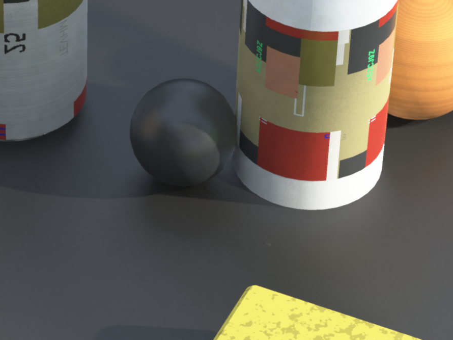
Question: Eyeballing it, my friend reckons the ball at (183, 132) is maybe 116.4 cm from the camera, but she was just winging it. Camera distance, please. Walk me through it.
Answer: True size ≈ 4.2 cm
Endpoints: (139, 162), (227, 102)
Apparent size = √((227 - 139)² + (162 - 102)²) = 107 px
Focal length ≈ 2630 px
Depth = focal length × true size / apparent size = 2630 × 4.2 / 107 = 103.2 cm
